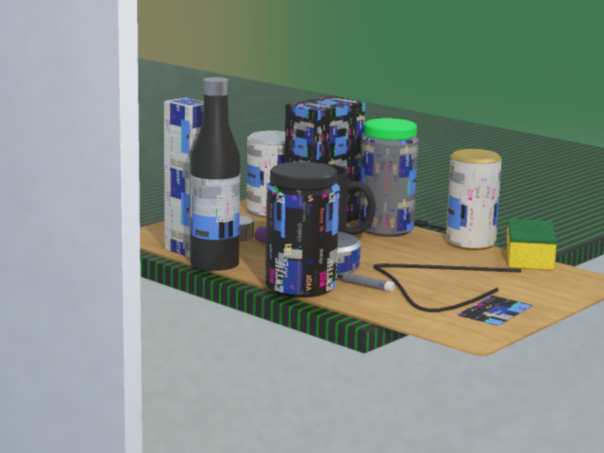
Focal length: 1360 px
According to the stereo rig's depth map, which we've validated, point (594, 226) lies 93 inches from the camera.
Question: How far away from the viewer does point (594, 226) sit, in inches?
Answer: According to the information above, 93 inches.

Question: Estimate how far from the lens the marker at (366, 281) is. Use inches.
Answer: Depth: 79 inches.

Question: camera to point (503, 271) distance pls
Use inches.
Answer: Depth: 82.5 inches.

